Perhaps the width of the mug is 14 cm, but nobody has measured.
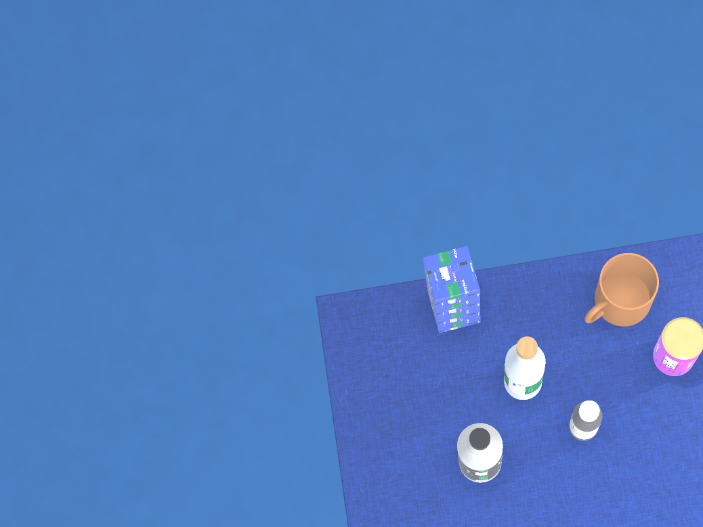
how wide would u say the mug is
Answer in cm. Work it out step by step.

Depth: about 223.9 cm
Edge pixels: (598, 283), (652, 302)
Size in pixels = sqrt((652 - 598)^2 + (302 - 283)^2) = 57 px
Focal length: about 1390 px
Physical size = depth * size in pixels / focal length = 223.9 * 57 / 1390 = 9.2 cm
